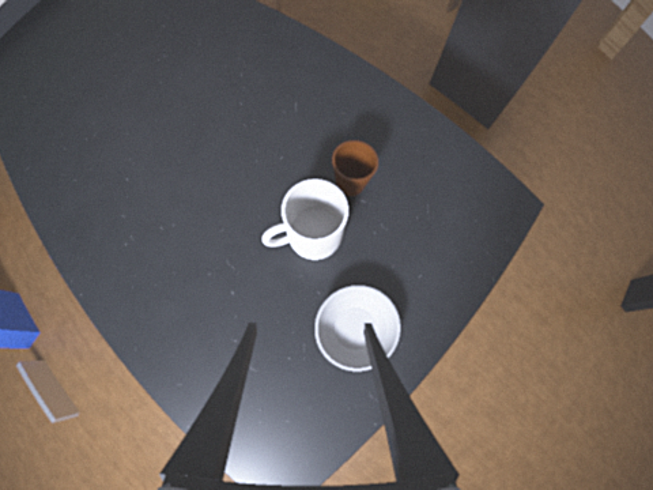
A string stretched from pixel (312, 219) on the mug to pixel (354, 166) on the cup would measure 4.5in.
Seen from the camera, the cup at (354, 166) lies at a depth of 22.3in.
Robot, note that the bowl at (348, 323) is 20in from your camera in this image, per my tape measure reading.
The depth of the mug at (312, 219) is 21.4in.
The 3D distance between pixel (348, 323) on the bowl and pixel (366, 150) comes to 10.1in.
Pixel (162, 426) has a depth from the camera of 49.7in.
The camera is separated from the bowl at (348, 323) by 20in.
